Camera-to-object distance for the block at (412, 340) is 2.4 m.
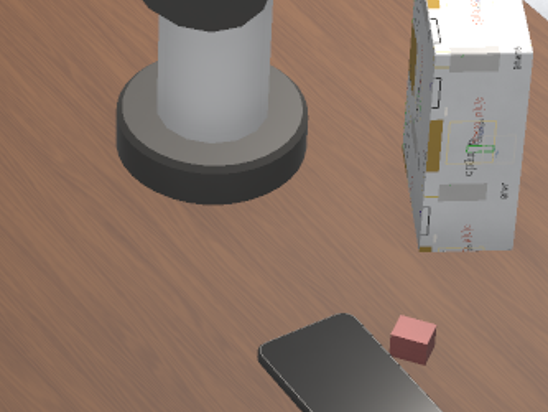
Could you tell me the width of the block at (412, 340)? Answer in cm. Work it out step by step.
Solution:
Distance from the camera ≈ 240.0 cm (given)
Edges: (392, 334), (433, 346)
Size in pixels = √((433 − 392)² + (346 − 334)²) = 43 px
Focal length ≈ 3710 px
True size = distance from the camera × size in pixels / focal length = 240.0 × 43 / 3710 = 2.8 cm
